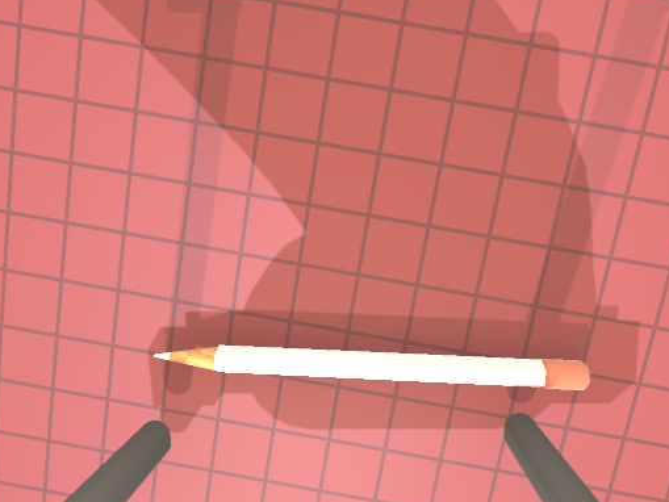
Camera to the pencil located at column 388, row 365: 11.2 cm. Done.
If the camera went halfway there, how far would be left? 5.6 cm
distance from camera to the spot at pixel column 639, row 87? 10.5 cm
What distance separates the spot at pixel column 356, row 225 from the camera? 11.7 cm
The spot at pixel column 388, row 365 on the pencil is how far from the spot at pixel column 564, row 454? 6.3 cm
